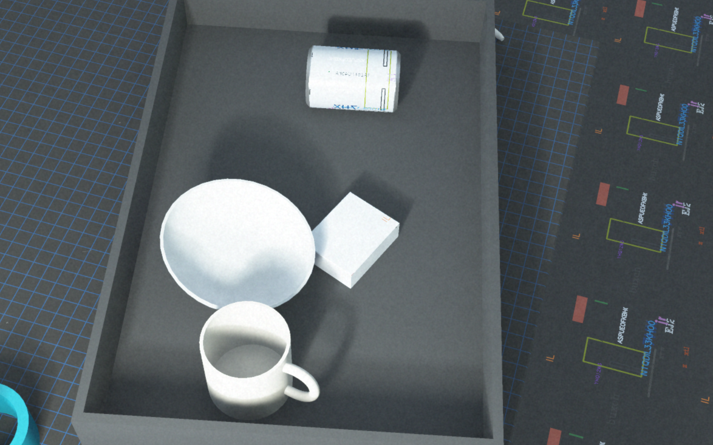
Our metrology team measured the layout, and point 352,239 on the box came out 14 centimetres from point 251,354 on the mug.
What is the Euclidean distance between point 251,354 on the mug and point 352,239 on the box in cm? From what you told me, 14 centimetres.
